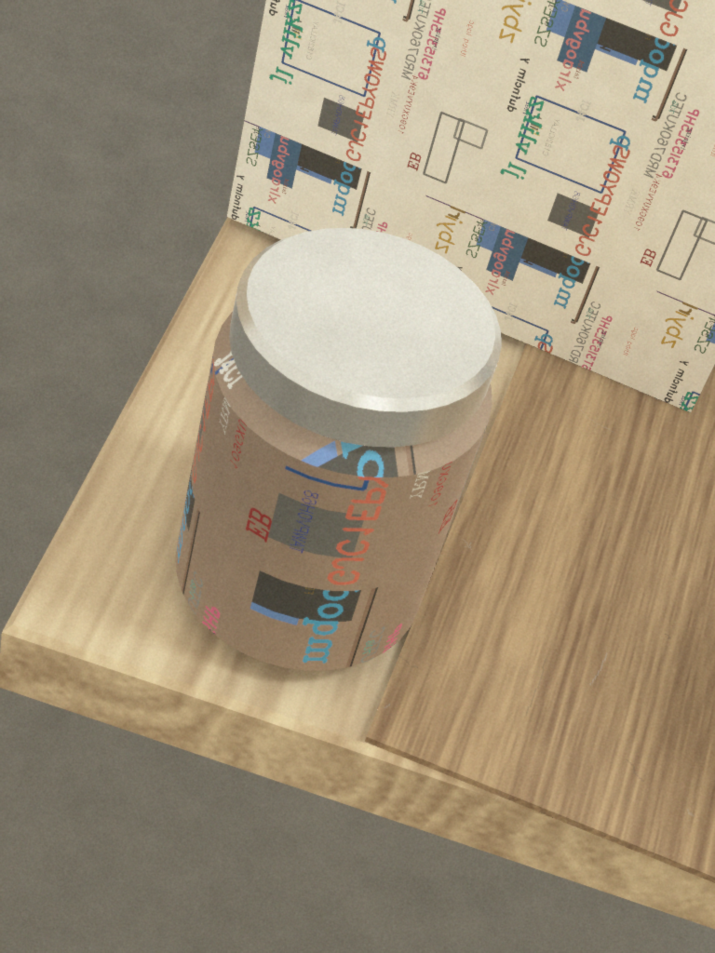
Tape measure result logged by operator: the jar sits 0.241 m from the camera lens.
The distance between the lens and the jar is 0.241 m.
